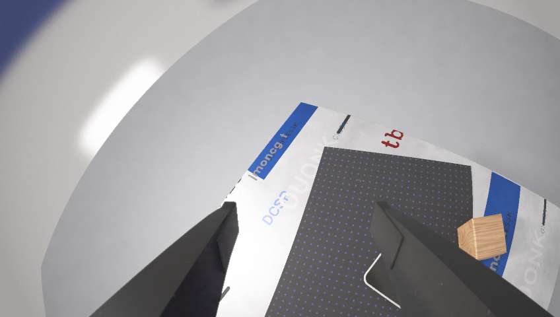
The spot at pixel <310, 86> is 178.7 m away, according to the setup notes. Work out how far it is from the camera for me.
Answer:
I think there's been a mix-up: it looks like 178.7cm, not 178.7 m.
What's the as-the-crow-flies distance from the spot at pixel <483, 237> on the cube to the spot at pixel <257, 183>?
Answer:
Roughly 32.1cm.
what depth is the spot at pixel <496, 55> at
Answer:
It's roughly 122.7cm from the lens.
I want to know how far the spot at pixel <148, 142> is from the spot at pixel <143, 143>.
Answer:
~11cm
